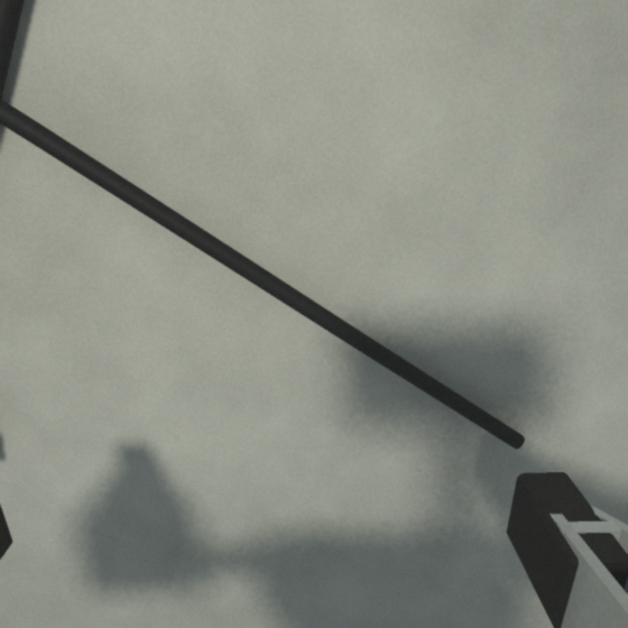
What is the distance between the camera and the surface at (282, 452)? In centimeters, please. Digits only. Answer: 14.5
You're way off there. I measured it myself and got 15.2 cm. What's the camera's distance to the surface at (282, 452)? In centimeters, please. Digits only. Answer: 15.2
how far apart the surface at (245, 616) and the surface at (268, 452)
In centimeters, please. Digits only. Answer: 7.6
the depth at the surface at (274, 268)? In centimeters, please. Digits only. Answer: 13
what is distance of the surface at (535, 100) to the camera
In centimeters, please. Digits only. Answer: 11.8
